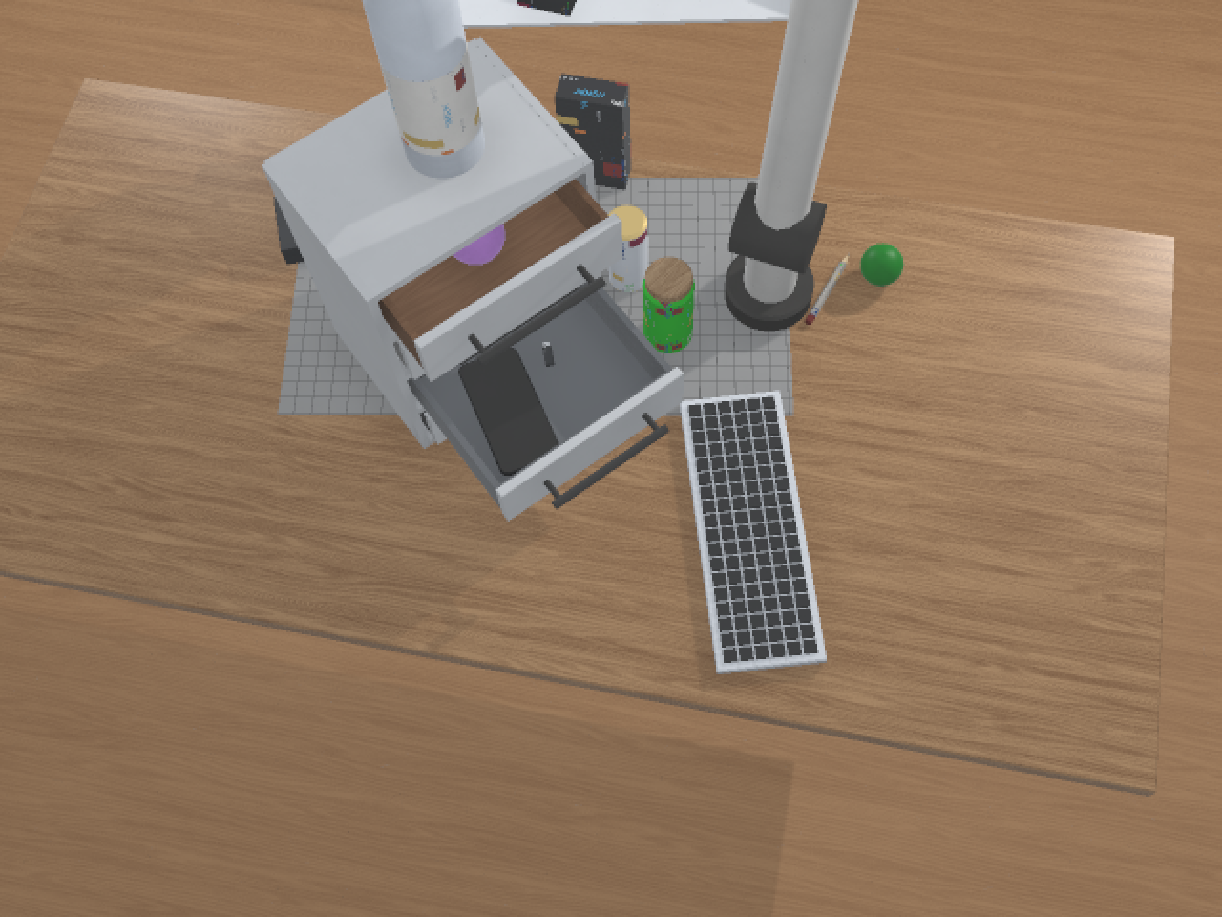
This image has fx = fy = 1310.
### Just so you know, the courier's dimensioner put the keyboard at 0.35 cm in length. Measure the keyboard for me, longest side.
I think there's been a mix-up: it looks like 0.35 meters, not 0.35 cm.

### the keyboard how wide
0.13 meters

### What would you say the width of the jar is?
0.06 meters

